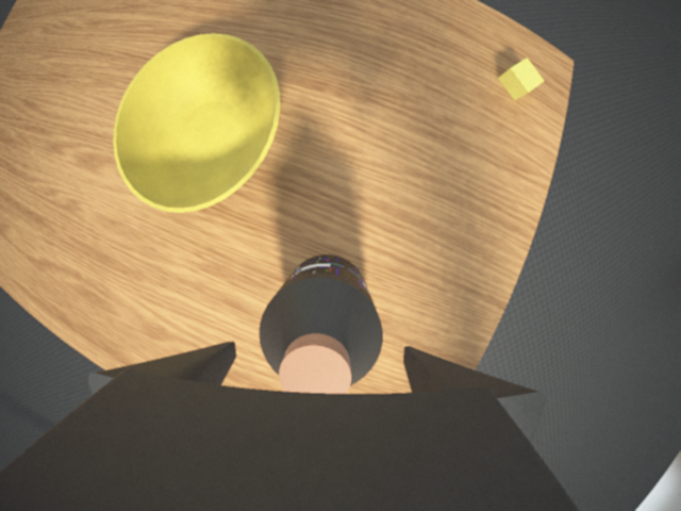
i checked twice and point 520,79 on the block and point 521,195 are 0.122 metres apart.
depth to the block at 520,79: 0.242 metres
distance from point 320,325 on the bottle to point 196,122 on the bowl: 0.243 metres
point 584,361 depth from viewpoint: 1.432 metres
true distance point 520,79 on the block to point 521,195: 0.122 metres
